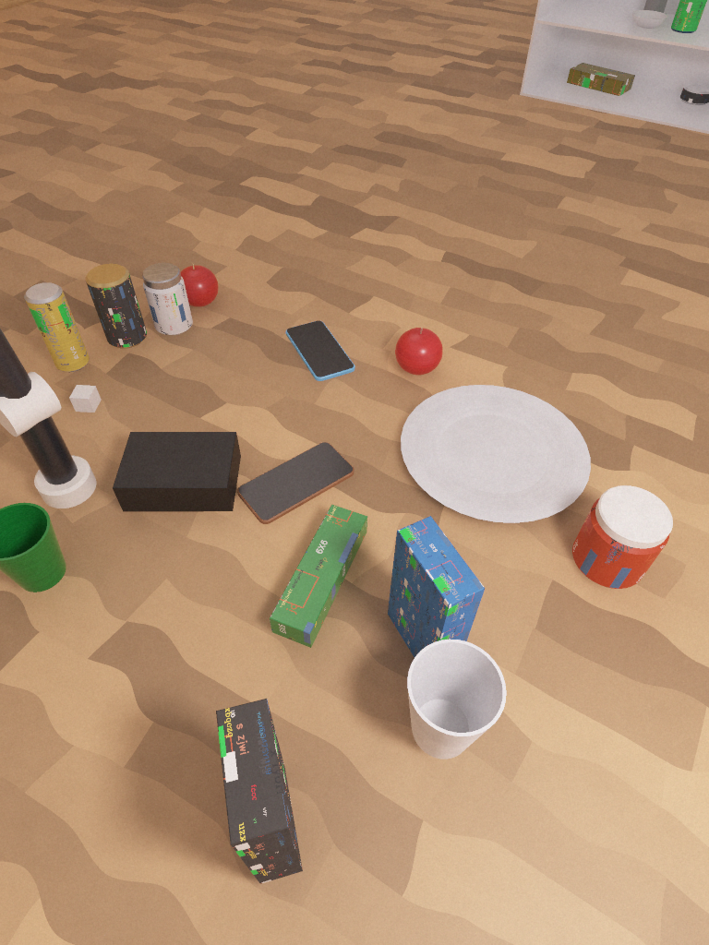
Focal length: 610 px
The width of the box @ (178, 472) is 0.108 m.
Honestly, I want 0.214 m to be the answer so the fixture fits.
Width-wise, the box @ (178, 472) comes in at 0.108 m.
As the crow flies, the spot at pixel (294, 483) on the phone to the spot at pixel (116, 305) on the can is 0.424 m.
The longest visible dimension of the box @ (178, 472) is 0.152 m.
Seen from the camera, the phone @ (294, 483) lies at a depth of 0.819 m.
